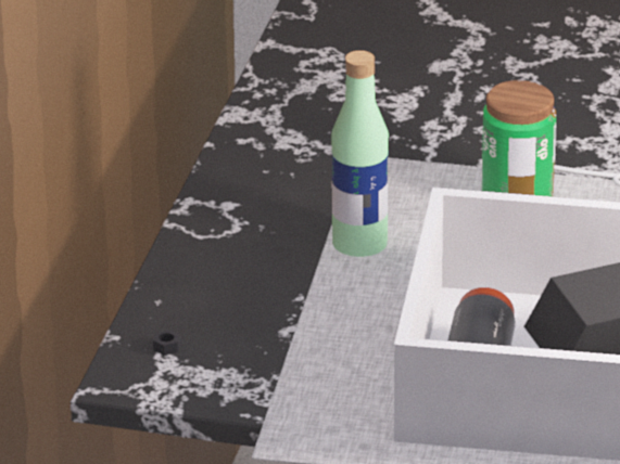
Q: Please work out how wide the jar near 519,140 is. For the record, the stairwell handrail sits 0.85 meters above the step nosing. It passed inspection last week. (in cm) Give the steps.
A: Depth ≈ 466.0 cm
Edges: (483, 137), (554, 139)
Apparent size = sqrt((554 - 483)^2 + (139 - 137)^2) = 71 px
Focal length ≈ 4290 px
Real size = depth * apparent size / focal length = 466.0 * 71 / 4290 = 7.7 cm
